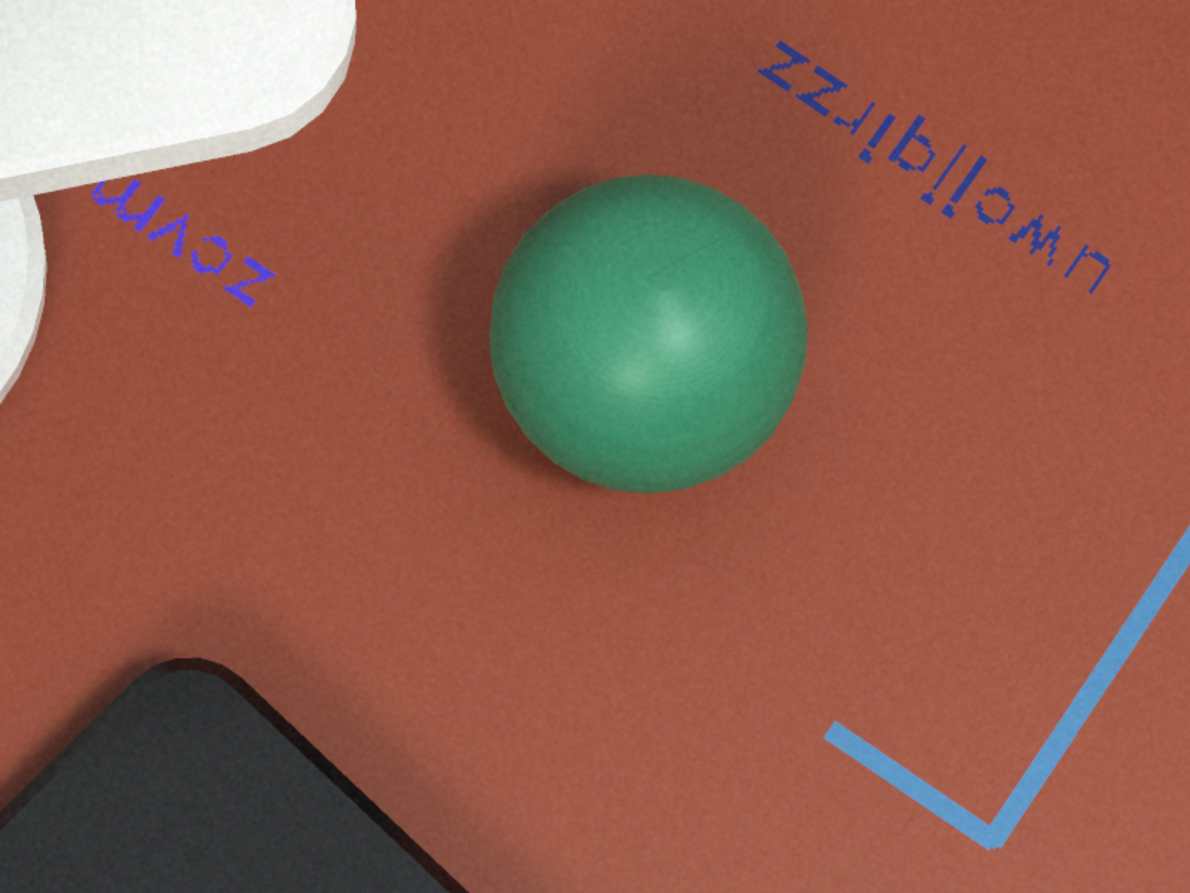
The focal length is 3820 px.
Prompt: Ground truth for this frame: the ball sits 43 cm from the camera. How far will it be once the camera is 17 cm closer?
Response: 26 cm

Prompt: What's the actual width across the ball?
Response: 4 cm

